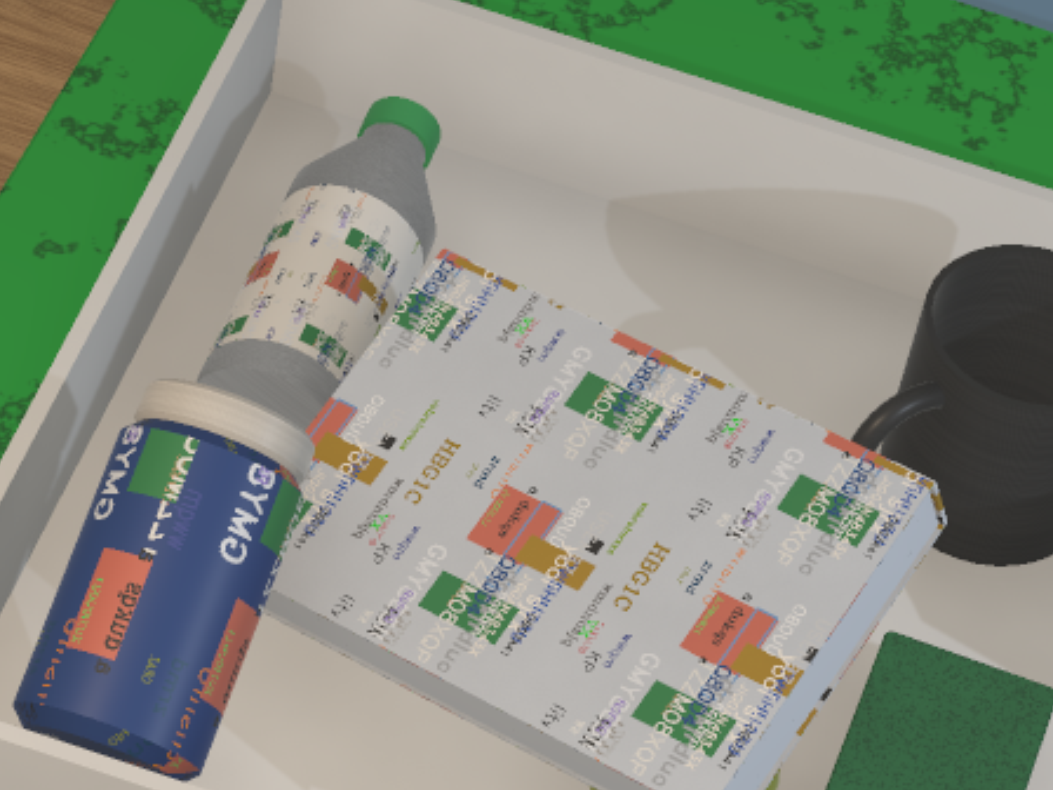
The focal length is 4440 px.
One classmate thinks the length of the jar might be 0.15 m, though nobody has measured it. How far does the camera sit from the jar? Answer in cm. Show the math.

True size ≈ 12.8 cm
Edge pixels: (101, 752), (237, 396)
Apparent size = √((237 − 101)² + (752 − 396)²) = 381 px
Distance from the camera = focal length × true size ÷ apparent size = 4440 × 12.8 ÷ 381 = 149.2 cm
